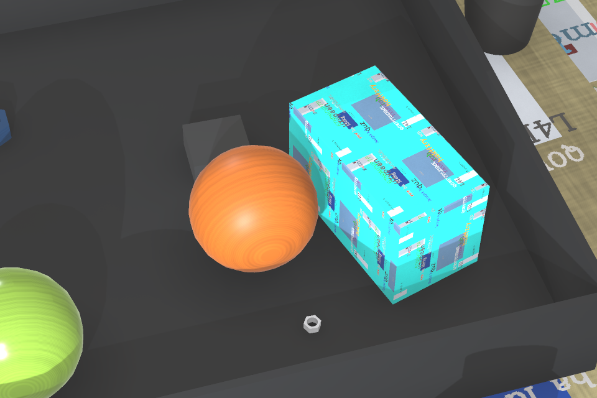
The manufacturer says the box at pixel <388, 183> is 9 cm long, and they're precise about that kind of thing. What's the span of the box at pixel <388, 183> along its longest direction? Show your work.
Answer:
Real size ≈ 9.0 cm (from the question)
So the length is 9.0 cm.
